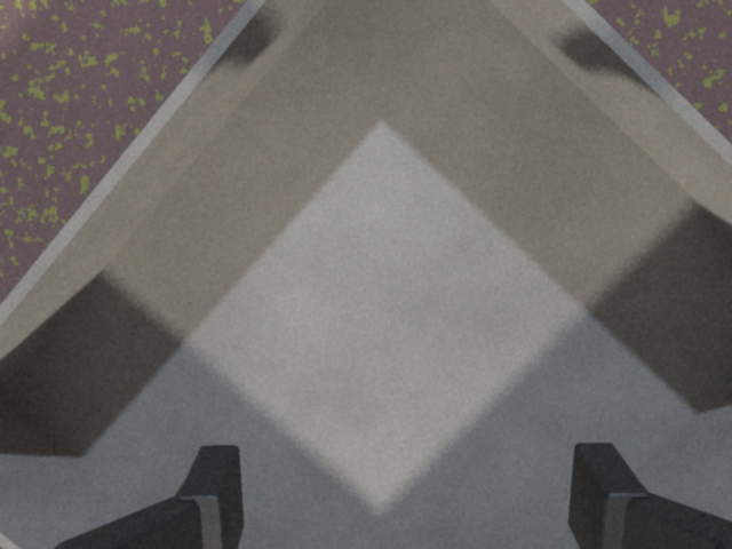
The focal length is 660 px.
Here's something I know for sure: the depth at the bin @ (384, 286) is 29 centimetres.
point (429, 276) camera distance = 28.8 centimetres.
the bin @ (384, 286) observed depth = 29 centimetres.
